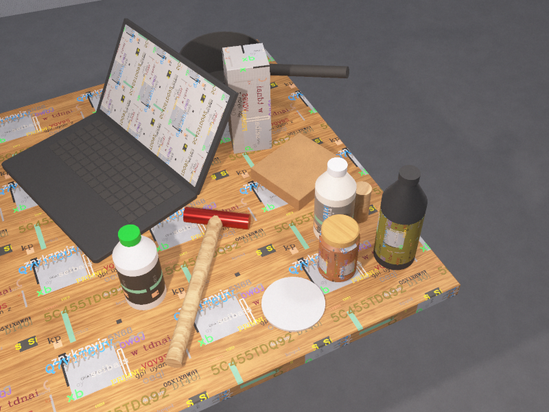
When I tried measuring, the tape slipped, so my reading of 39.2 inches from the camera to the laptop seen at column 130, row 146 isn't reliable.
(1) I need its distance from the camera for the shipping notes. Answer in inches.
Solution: 47.8
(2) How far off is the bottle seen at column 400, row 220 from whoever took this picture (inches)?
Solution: 37.1
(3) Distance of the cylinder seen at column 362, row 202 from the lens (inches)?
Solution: 41.6
